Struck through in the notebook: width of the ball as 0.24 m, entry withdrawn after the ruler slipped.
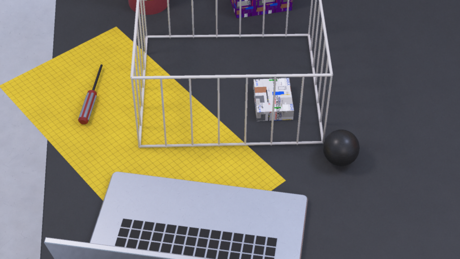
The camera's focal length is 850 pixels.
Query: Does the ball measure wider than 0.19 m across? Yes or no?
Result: No.
